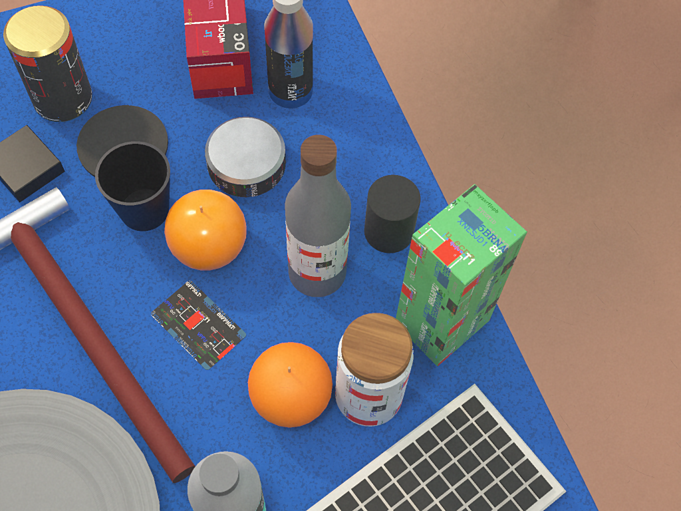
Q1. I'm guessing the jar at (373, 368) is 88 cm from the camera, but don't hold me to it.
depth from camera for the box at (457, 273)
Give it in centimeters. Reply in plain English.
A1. Measured from the camera, the box at (457, 273) is 78.5 cm away.

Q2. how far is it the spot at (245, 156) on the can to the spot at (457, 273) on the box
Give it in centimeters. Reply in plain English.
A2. As the crow flies, the spot at (245, 156) on the can to the spot at (457, 273) on the box is 32.5 cm.

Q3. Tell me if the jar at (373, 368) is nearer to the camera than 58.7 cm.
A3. No.

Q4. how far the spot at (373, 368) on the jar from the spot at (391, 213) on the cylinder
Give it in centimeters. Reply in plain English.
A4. A string stretched from the spot at (373, 368) on the jar to the spot at (391, 213) on the cylinder would measure 19.7 cm.

